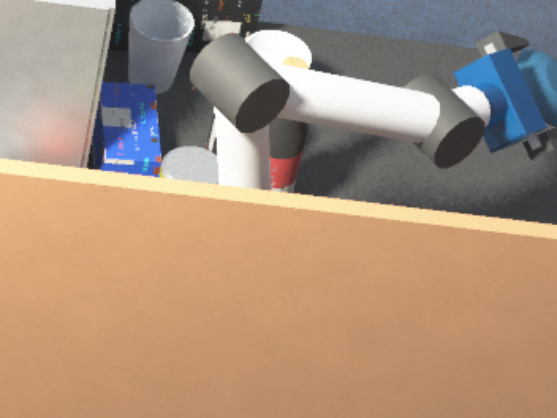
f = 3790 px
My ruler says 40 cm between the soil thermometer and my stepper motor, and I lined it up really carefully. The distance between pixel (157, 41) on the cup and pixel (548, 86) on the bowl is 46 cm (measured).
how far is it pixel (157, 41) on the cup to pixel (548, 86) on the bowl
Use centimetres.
46

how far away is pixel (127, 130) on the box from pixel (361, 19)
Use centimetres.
178

